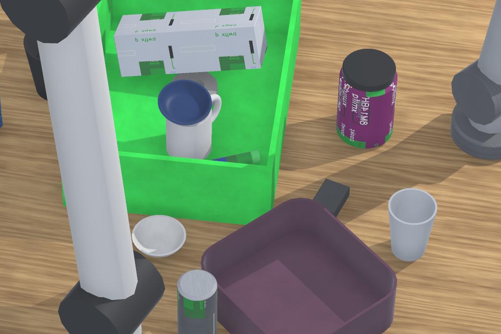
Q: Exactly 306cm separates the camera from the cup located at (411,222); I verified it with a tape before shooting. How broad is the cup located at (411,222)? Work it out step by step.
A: Distance ≈ 306.0 cm (your figure)
Opposite edges: (389, 224), (432, 224)
Span in the image = 432 − 389 = 43 px
Focal length ≈ 2210 px
True span = distance × span in the image / focal length = 306.0 × 43 / 2210 = 6.0 cm
